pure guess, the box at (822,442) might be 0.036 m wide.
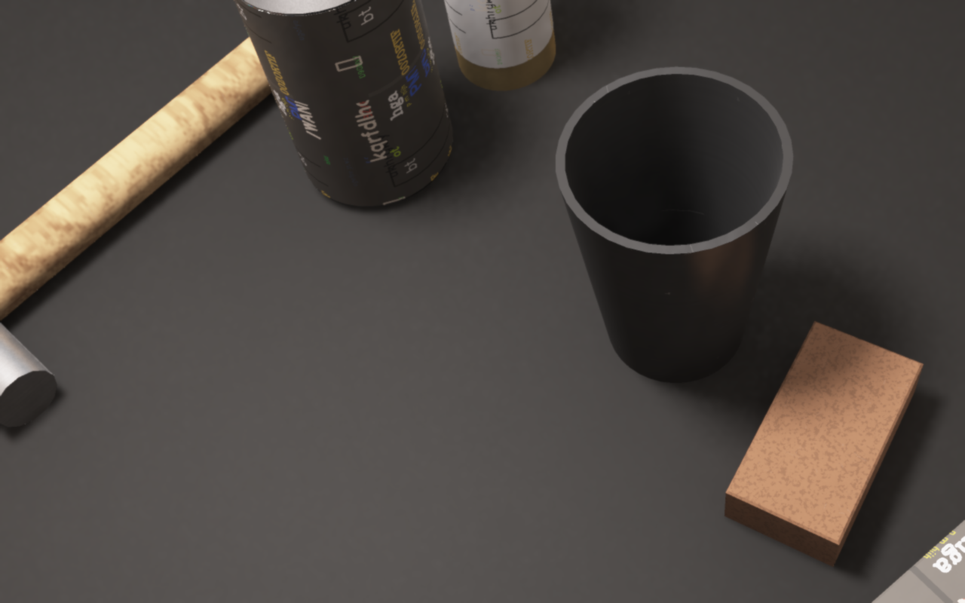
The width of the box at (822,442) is 0.041 m.
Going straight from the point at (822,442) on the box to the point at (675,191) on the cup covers 0.104 m.
